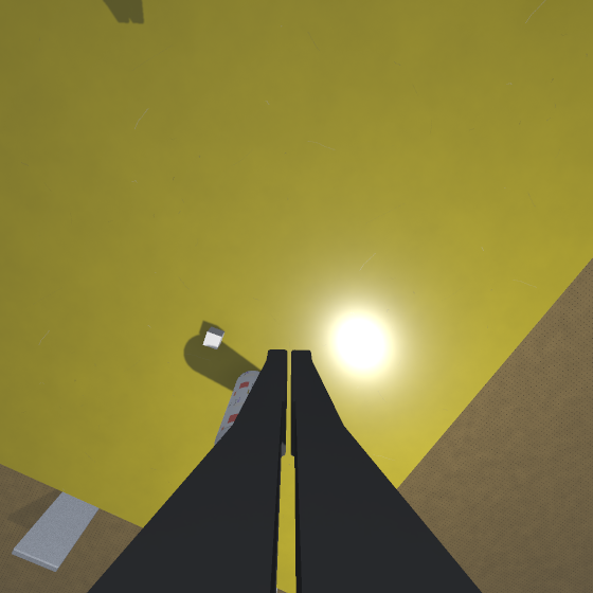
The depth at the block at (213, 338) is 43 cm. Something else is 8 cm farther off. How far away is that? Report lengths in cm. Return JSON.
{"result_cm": 51}

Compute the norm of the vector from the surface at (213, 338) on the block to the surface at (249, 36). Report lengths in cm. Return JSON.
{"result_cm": 38}

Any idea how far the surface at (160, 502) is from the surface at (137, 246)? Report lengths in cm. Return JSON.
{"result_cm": 44}

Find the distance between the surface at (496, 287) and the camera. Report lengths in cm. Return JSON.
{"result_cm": 43}

